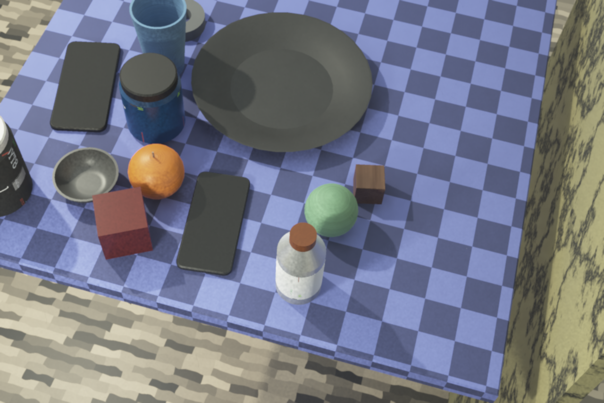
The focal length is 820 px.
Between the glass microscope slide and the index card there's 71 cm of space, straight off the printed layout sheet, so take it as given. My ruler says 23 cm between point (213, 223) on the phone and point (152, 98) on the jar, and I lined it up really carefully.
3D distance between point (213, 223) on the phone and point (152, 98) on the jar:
23 cm
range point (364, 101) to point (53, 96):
57 cm
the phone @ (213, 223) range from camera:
136 cm
